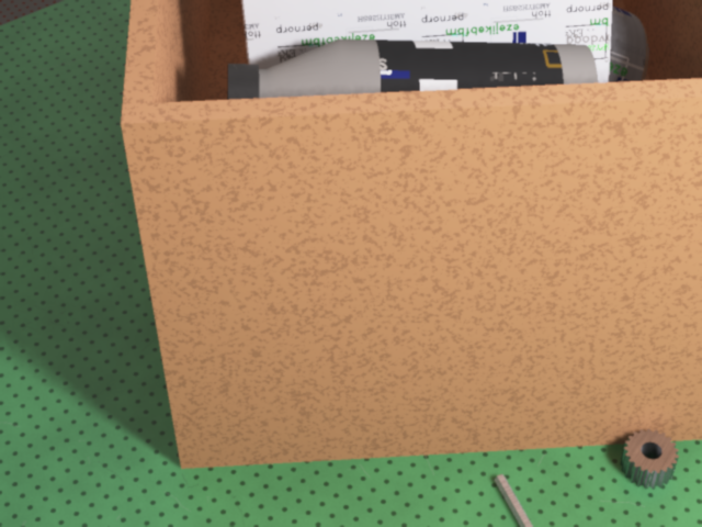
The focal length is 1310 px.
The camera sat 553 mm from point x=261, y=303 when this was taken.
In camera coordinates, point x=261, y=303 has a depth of 553 mm.
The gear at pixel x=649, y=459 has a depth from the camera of 623 mm.
